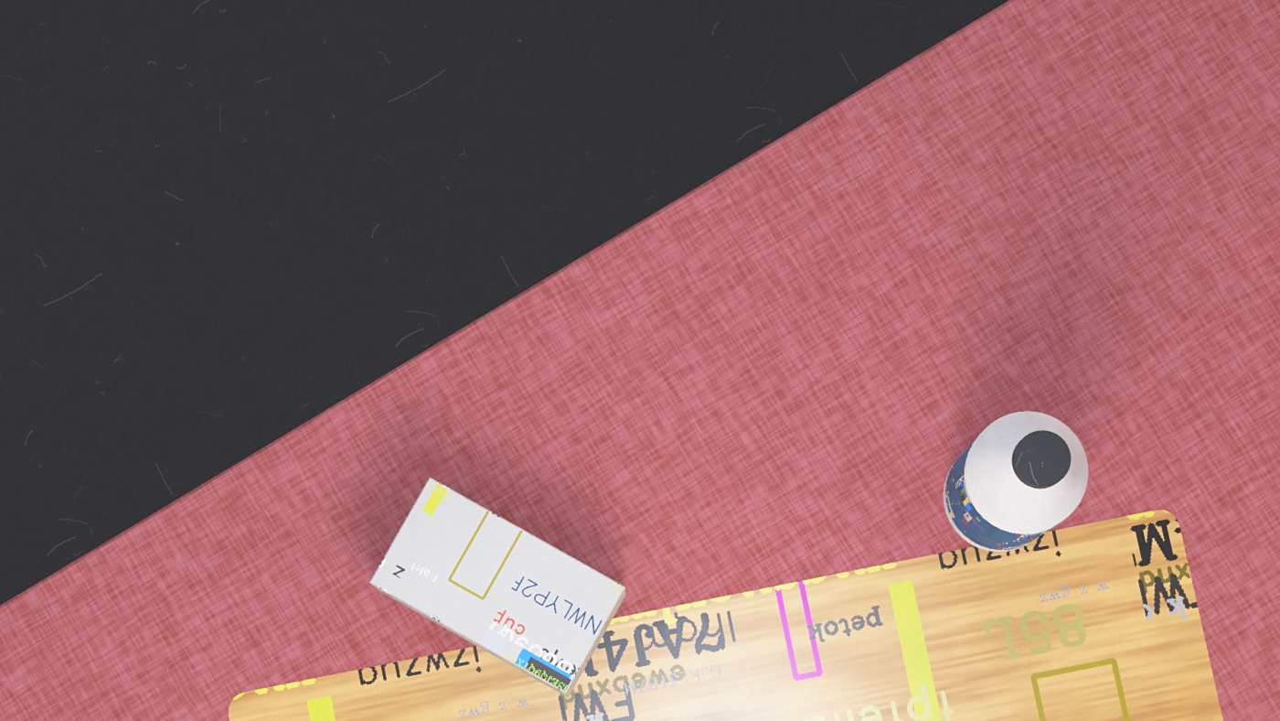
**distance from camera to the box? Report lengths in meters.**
1.8 meters

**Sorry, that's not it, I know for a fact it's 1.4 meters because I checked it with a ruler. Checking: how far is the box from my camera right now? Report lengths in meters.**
1.4 meters

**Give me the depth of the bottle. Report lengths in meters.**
1.32 meters

